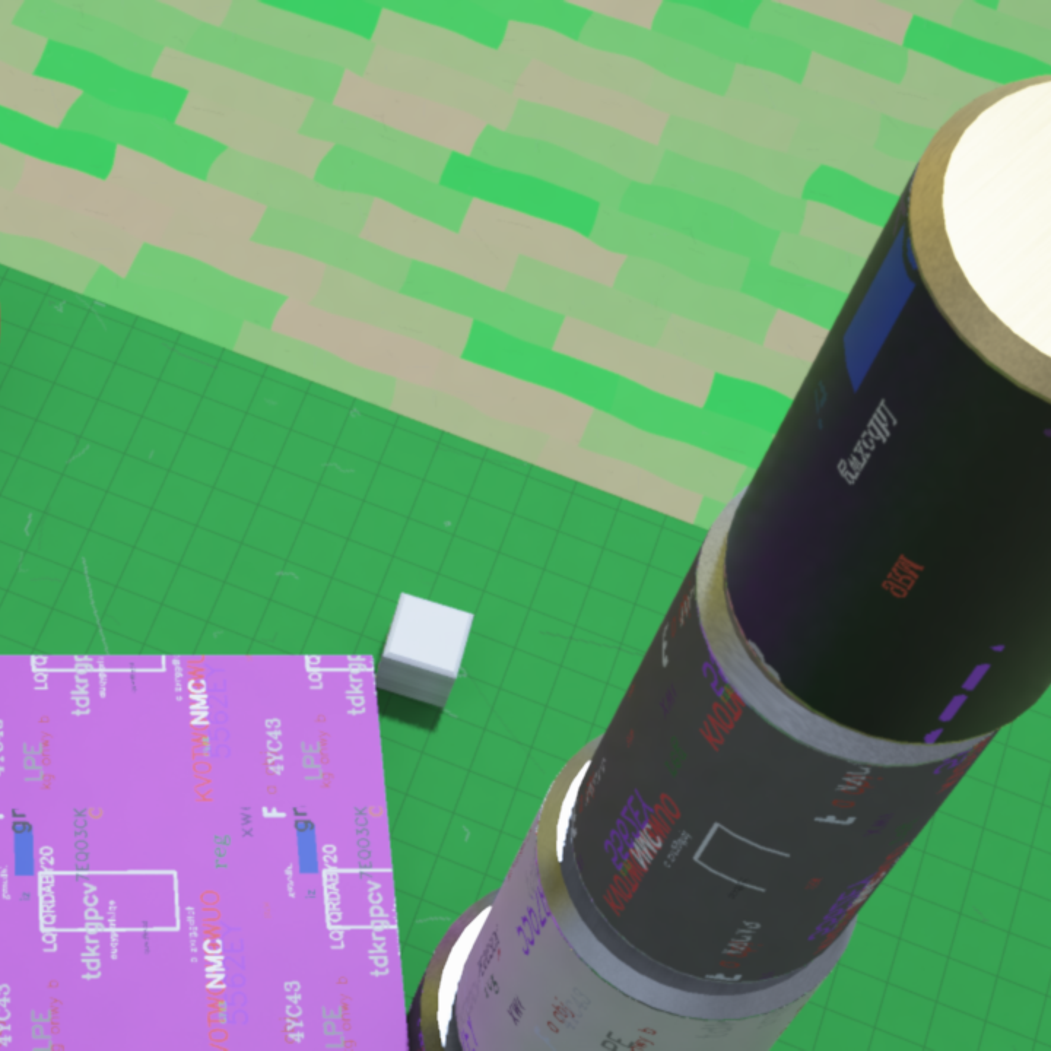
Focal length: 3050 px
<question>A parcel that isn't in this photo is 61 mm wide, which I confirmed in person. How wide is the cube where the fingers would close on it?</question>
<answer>21 mm</answer>
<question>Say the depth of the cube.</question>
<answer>843 mm</answer>
